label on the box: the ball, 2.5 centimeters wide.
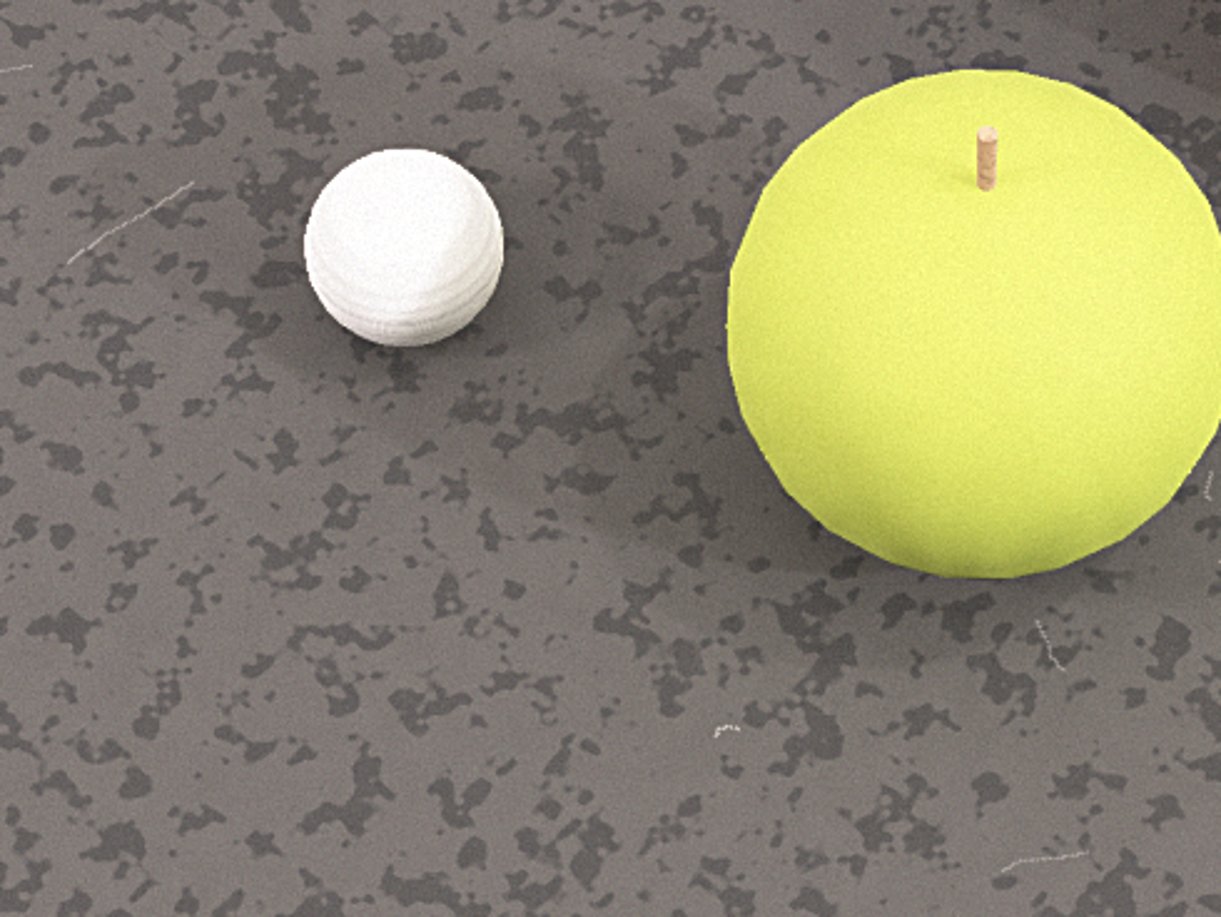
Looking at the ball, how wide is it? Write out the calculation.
Physical span = 2.5 cm (given)
So the width is 2.5 cm.
